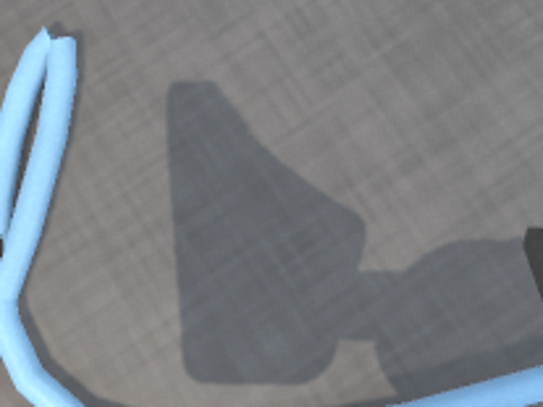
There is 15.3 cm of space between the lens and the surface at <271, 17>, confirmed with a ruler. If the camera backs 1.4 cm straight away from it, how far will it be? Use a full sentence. It works out to 16.7 cm.
